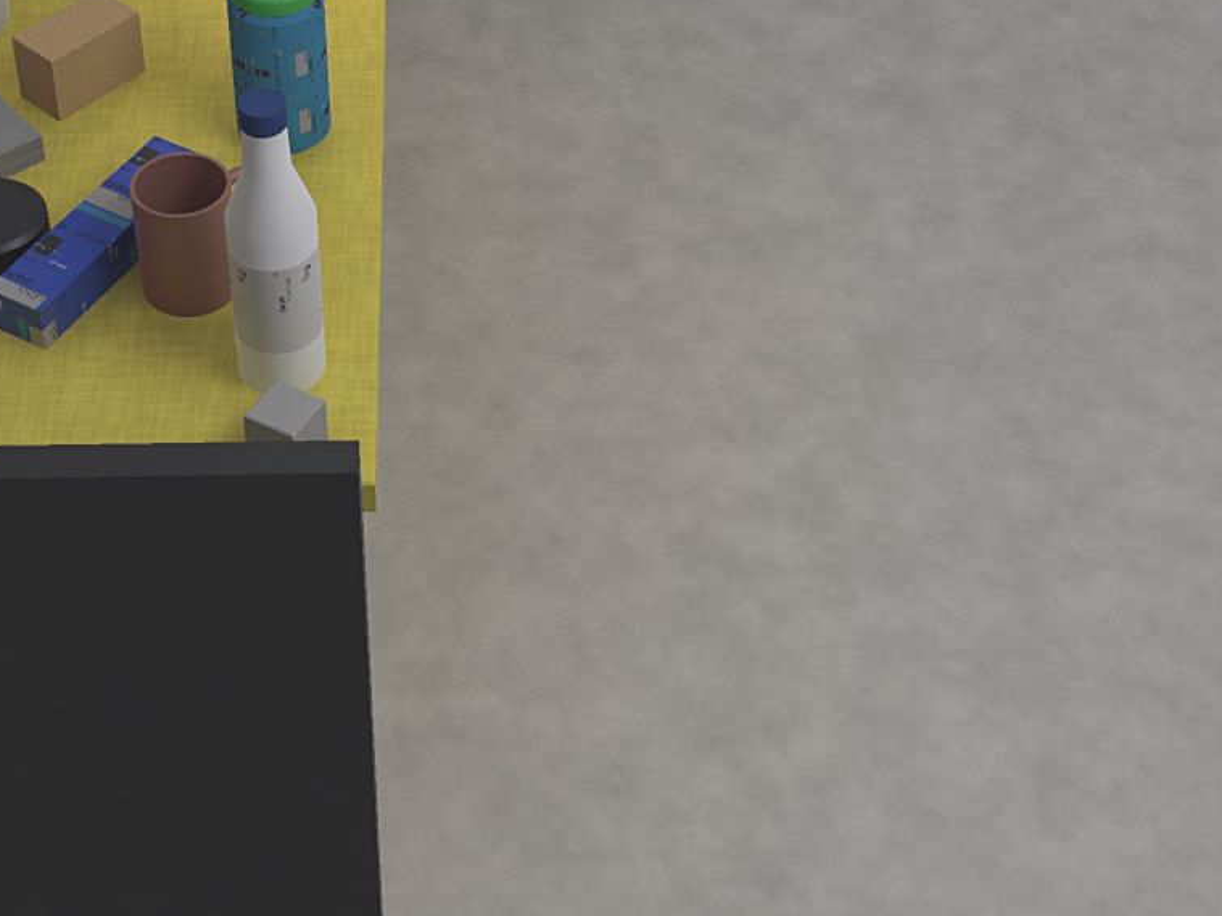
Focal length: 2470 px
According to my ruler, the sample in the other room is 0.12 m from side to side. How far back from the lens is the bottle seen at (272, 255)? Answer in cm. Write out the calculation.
Real size ≈ 5.8 cm
Opposite edges: (228, 243), (317, 236)
Size in pixels = √((317 − 228)² + (243 − 236)²) = 89 px
Distance = focal length × real size / size in pixels = 2470 × 5.8 / 89 = 161.0 cm
